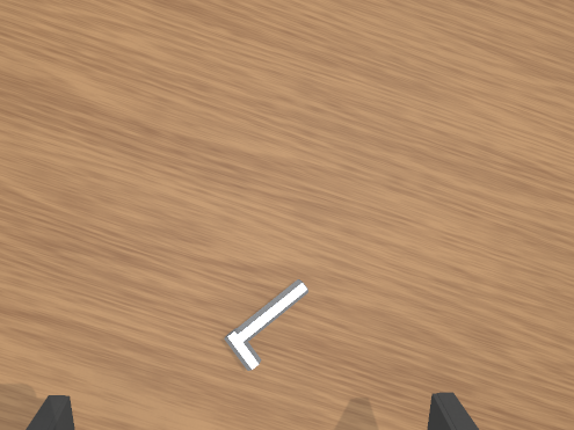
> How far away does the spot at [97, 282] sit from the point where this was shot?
About 15.9 cm
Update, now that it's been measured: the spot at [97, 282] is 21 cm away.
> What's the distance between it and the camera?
21 cm
